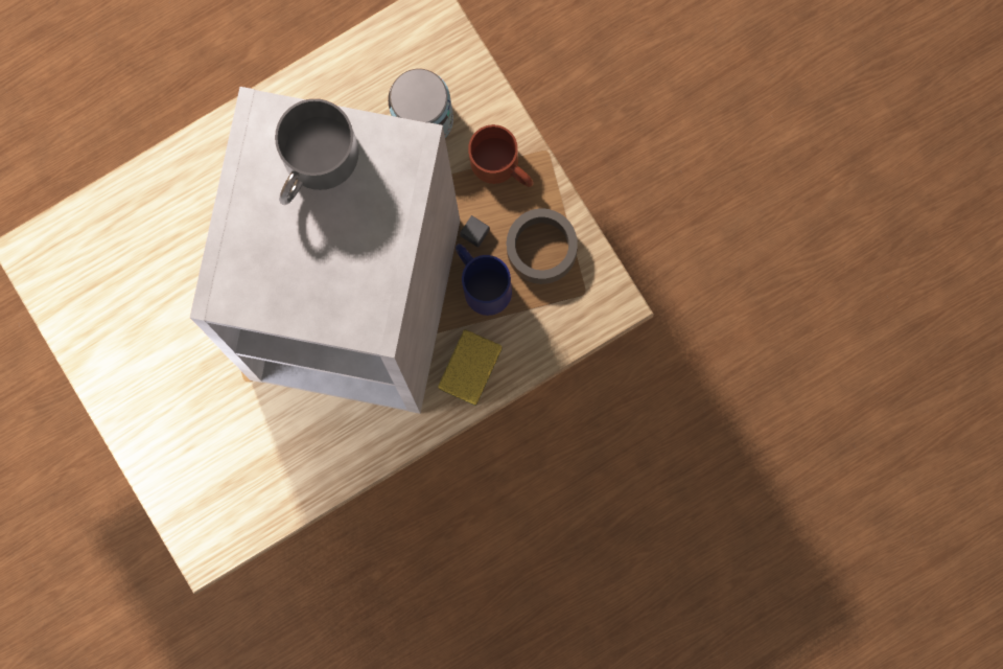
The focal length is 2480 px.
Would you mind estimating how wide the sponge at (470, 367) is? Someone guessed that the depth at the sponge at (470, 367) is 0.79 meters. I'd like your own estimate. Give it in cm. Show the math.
Distance from the camera ~ 348.4 cm
Opposite edges: (450, 358), (489, 376)
Size in pixels = sqrt((489 - 450)**2 + (376 - 358)**2) = 43 px
True size = distance from the camera * size in pixels / focal length = 348.4 * 43 / 2480 = 6.0 cm
